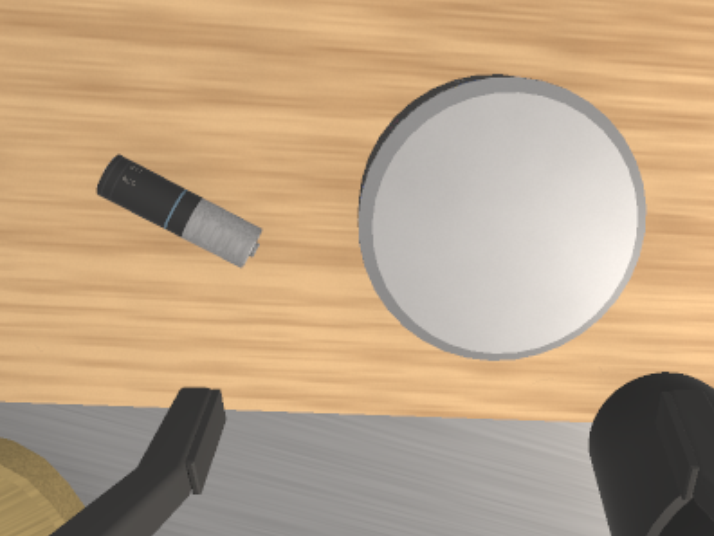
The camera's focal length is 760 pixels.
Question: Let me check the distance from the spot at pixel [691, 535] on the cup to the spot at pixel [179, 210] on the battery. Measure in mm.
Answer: 204

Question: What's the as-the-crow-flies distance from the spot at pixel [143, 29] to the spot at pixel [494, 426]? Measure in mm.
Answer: 178

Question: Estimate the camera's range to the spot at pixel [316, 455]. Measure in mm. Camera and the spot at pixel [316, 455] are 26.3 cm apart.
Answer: 263

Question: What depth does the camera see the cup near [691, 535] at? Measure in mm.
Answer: 246

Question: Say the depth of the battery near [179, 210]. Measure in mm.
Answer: 225

